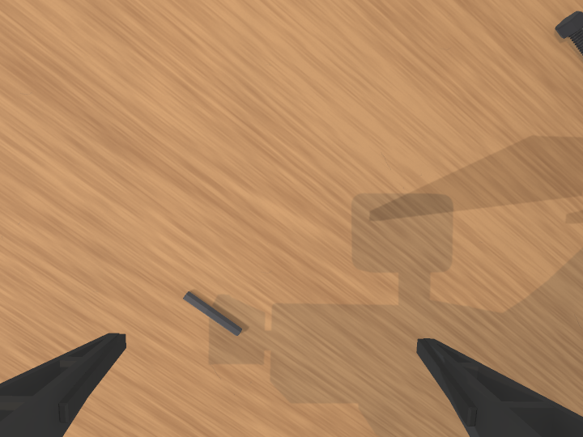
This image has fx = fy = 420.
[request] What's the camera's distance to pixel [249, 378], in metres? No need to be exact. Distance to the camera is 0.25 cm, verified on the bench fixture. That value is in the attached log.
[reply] That 0.25 cm doesn't fit this picture. I'd estimate 0.25 m.
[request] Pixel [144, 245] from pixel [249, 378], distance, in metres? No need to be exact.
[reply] 0.1 m
